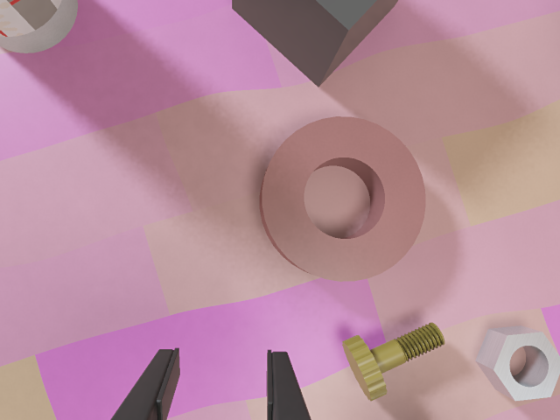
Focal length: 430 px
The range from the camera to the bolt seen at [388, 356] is 169 mm.
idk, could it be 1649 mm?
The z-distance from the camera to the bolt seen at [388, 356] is 169 mm.
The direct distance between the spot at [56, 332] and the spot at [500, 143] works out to 207 mm.
